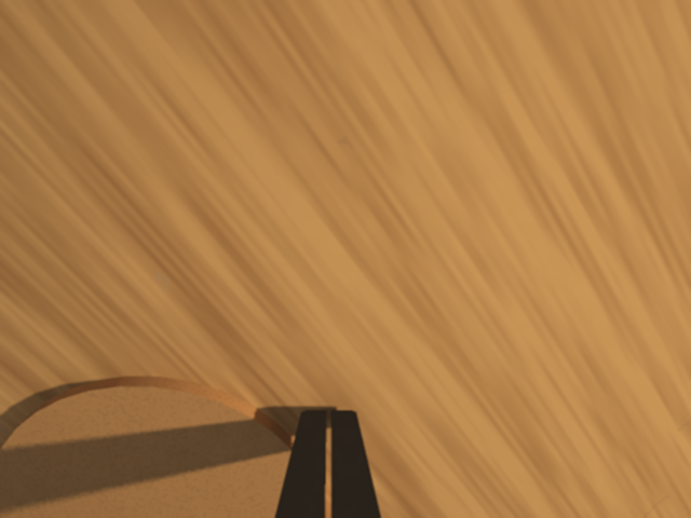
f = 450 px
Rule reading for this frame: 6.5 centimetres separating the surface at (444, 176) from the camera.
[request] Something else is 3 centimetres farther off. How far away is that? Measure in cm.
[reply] 9.5 centimetres
